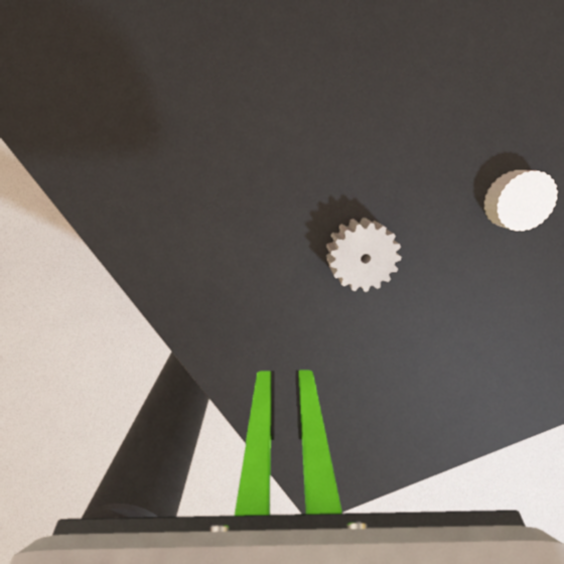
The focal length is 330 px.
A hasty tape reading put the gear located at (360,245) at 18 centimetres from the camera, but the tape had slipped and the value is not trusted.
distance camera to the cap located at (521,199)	22 centimetres
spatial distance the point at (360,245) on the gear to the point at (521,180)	11 centimetres
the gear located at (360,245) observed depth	22 centimetres
